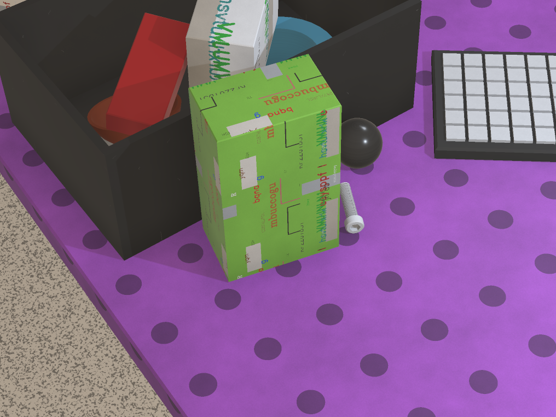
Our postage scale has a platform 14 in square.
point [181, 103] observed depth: 43 in
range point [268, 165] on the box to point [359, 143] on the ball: 5.9 in
